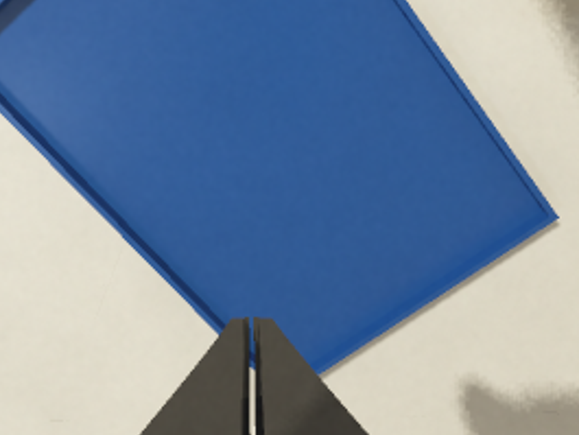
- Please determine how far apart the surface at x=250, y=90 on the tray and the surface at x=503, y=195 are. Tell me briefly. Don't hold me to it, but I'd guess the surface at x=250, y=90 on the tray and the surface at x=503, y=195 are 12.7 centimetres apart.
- I'd say 14.3 centimetres.
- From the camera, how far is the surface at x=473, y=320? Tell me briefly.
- About 33.7 centimetres from the camera.
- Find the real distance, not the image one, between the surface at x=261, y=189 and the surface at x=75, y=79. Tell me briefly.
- Approximately 10.7 centimetres.
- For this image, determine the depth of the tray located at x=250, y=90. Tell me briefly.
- About 27.4 centimetres from the camera.
